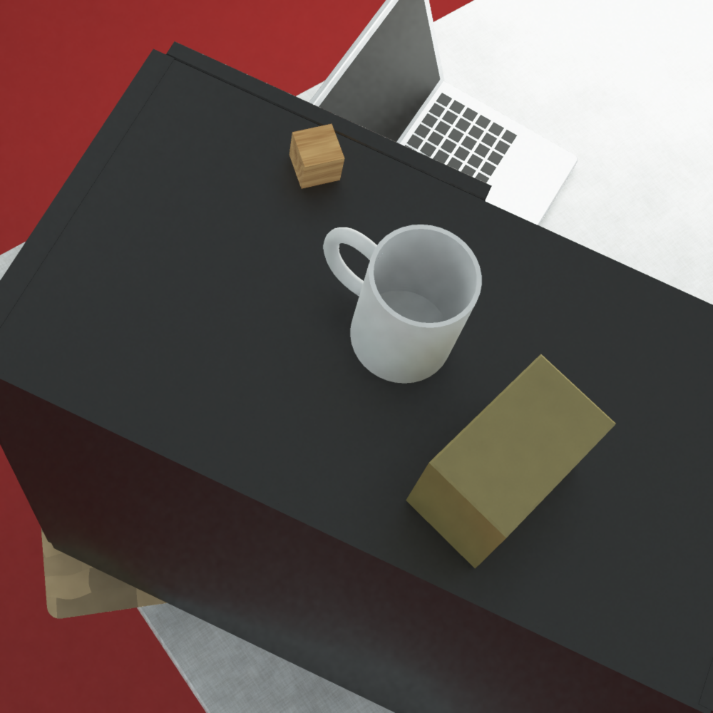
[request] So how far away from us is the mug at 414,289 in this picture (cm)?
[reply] 79.7 cm
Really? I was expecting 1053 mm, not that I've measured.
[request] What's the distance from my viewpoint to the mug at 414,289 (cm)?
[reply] 79.7 cm
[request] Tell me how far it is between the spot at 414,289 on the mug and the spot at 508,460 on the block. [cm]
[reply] 16.6 cm
